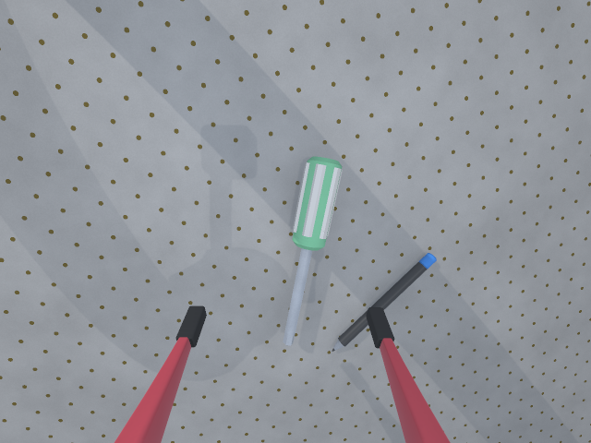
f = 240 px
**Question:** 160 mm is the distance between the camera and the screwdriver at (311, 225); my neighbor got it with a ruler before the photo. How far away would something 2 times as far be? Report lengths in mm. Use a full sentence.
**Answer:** It works out to 320 mm.

